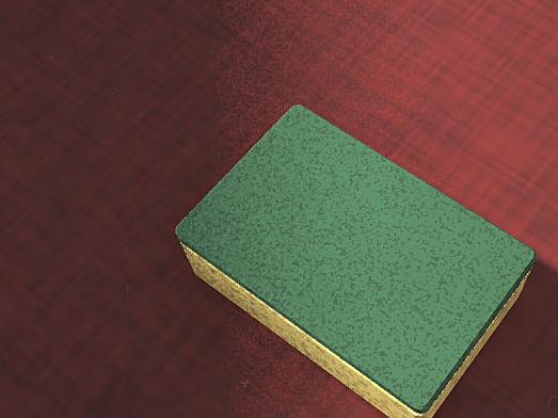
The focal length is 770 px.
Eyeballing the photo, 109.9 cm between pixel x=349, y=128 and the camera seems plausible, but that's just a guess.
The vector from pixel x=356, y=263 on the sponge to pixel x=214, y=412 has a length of 6.8 cm.
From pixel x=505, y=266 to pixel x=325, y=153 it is 7 cm.
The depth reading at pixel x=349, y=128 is 30 cm.
